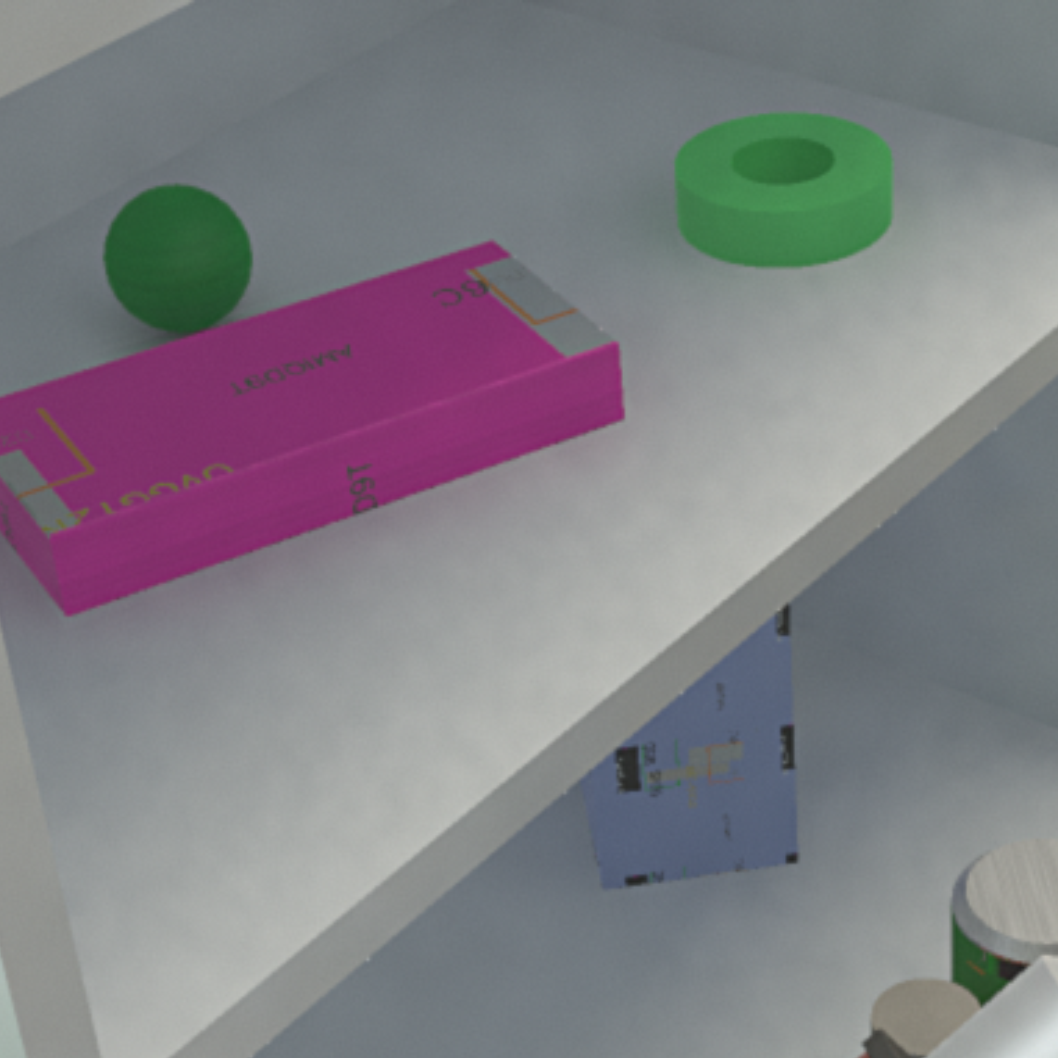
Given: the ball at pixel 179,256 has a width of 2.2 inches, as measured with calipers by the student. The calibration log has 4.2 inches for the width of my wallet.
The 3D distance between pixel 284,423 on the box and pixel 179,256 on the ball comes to 4.9 inches.
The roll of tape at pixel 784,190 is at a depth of 46.2 inches.
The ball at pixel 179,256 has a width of 2.2 inches.
